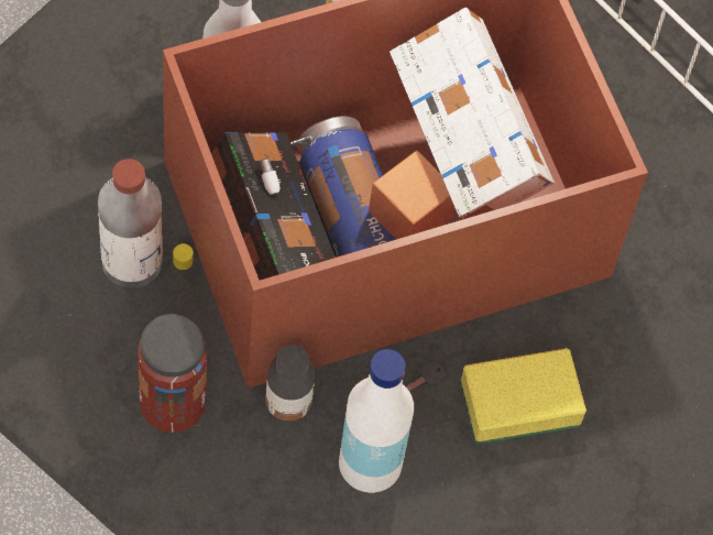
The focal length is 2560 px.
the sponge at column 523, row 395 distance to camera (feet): 8
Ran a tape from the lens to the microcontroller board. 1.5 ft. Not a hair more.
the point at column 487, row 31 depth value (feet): 8.4
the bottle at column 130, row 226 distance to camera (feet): 7.8
